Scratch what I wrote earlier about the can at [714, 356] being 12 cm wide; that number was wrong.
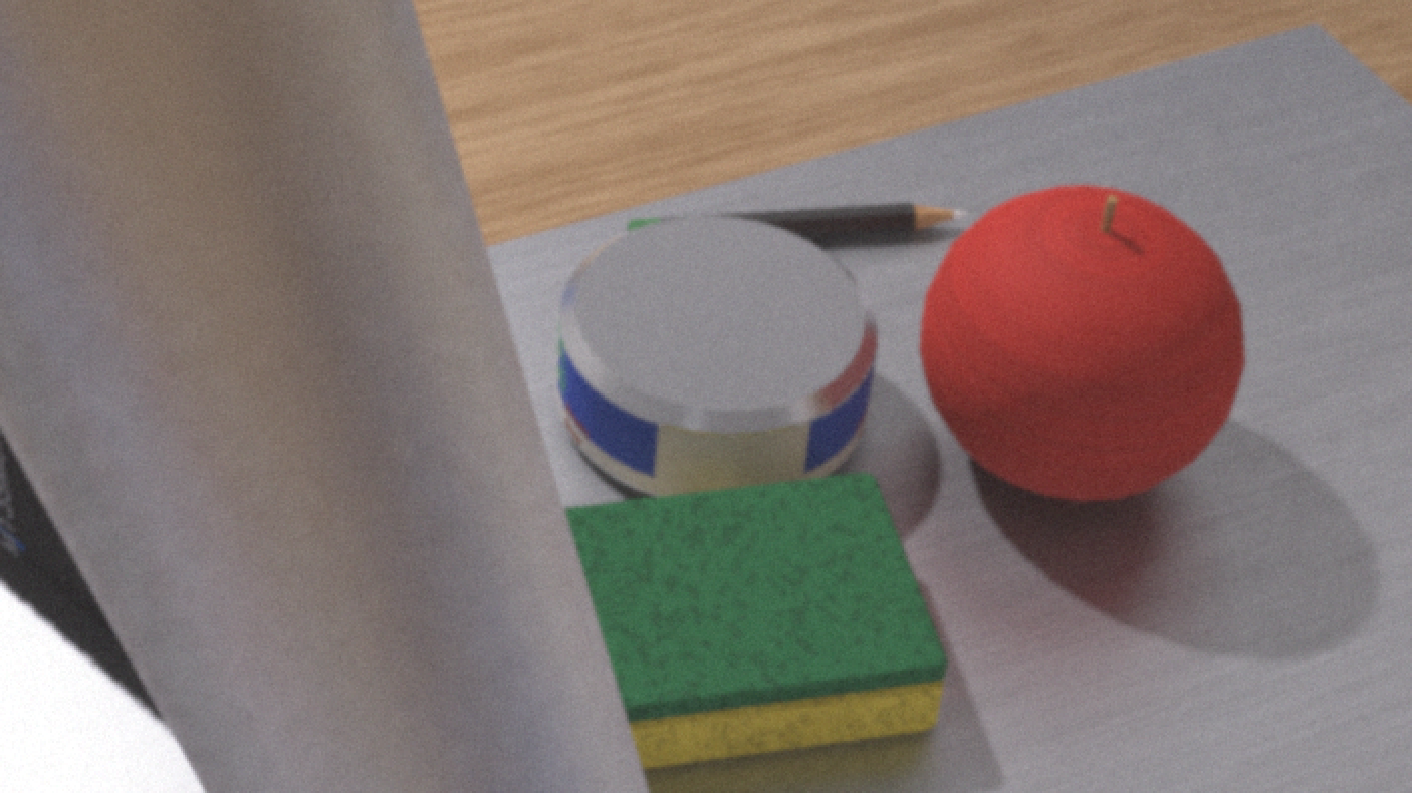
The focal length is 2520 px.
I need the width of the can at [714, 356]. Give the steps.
Depth ≈ 65.8 cm
Edges: (557, 356), (874, 356)
Apparent size = 874 − 557 = 317 px
Physical size = depth × apparent size / focal length = 65.8 × 317 / 2520 = 8.3 cm
